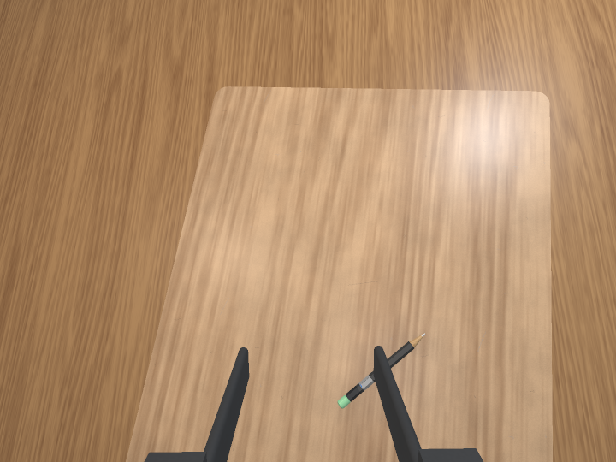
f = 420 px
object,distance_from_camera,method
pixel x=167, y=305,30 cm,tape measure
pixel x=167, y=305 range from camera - 30 cm
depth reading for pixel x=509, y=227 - 27 cm
